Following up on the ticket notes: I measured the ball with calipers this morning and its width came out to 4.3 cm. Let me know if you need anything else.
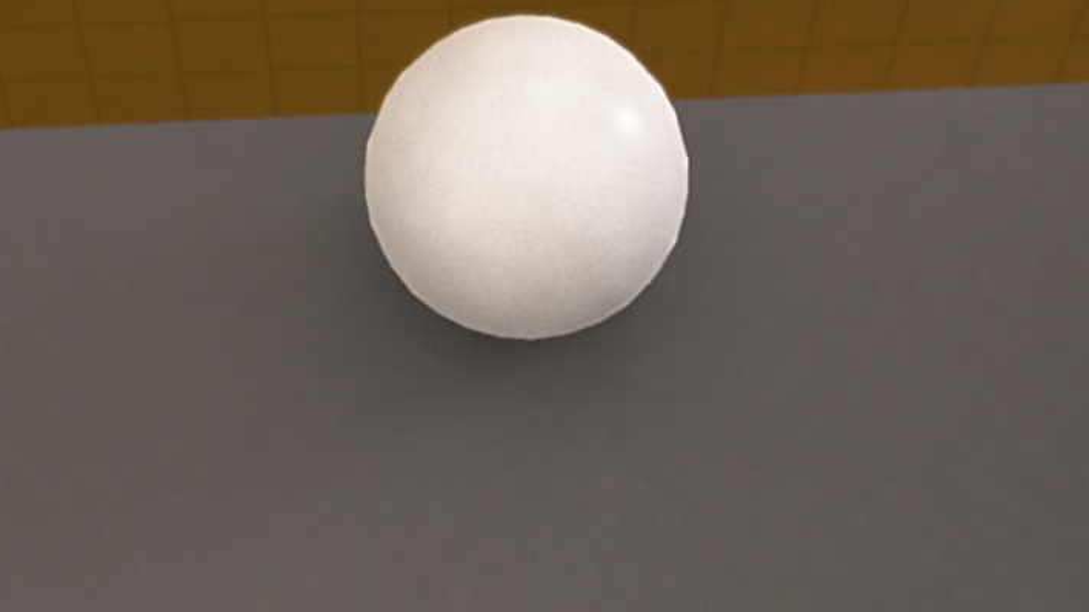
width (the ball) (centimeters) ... 4.3
